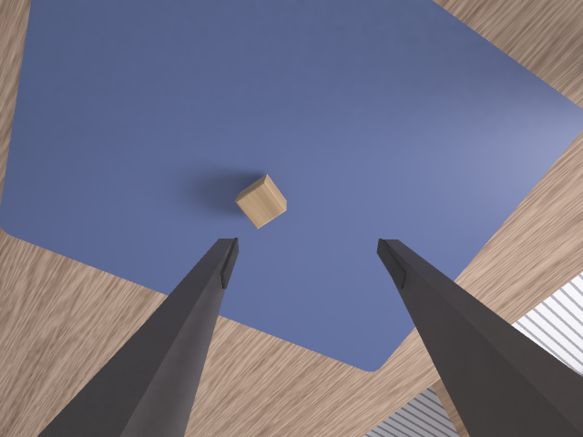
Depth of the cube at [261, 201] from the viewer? 0.22 m
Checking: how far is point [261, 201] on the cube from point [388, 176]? 0.12 m
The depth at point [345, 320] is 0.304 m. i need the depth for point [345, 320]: 0.304 m
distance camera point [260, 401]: 0.351 m
